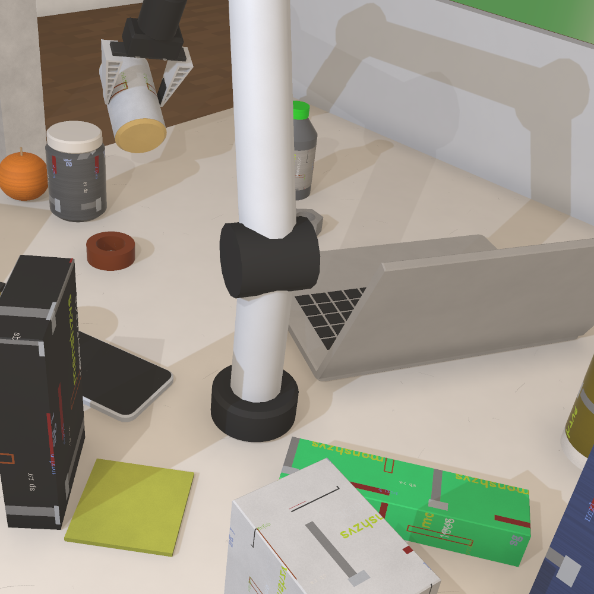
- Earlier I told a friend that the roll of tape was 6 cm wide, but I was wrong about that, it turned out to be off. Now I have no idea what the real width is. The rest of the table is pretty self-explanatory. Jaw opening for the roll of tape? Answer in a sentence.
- Width-wise, the roll of tape comes in at 5 cm.
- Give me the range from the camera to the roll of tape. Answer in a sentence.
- The camera sees the roll of tape at a depth of 88 cm.
